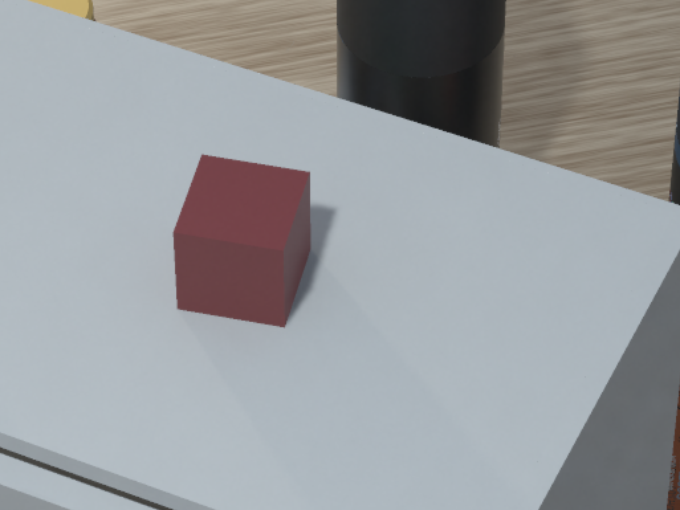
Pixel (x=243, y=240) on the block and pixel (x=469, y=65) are 422 mm apart.
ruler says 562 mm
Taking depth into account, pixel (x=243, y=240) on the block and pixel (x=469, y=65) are 562 mm apart.
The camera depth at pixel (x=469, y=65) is 2088 mm.
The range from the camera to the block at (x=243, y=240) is 1549 mm.
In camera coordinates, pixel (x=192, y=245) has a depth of 1556 mm.
